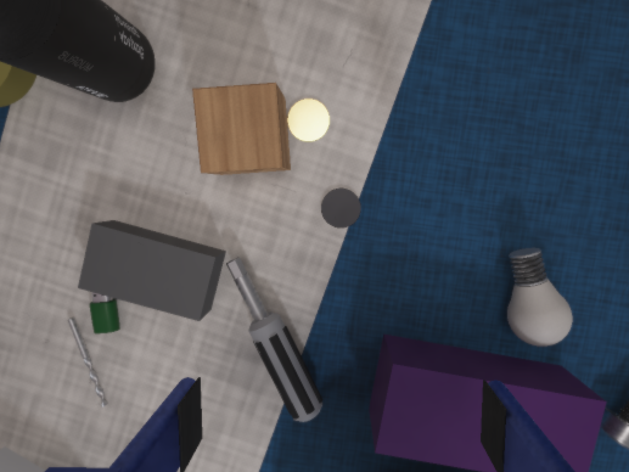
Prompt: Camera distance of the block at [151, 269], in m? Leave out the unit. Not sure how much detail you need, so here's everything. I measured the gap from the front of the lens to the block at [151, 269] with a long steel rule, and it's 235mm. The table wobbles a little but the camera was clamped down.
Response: 0.235

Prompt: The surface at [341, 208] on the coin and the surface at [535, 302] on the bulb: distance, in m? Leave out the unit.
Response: 0.115

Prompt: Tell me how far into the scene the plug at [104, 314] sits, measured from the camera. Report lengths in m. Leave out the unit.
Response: 0.253

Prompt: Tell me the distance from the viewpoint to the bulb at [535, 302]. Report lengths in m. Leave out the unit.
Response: 0.224

